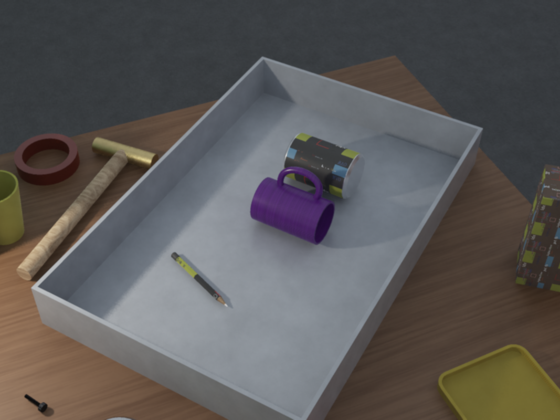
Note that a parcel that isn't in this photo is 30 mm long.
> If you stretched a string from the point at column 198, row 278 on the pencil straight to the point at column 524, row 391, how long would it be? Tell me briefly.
It's about 458 mm.
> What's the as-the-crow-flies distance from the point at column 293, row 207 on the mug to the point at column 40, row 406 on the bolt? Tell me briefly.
436 mm
